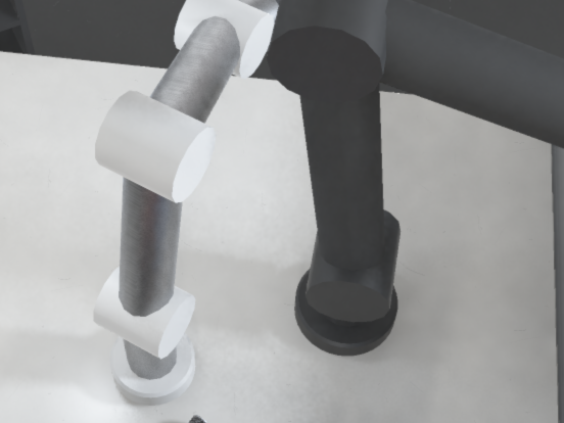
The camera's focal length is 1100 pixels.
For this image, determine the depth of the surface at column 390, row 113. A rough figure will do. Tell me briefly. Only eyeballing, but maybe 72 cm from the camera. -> Close to 169 cm.
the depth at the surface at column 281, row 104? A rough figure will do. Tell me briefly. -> Somewhere near 169 cm.
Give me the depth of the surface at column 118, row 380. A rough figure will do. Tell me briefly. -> About 141 cm from the camera.
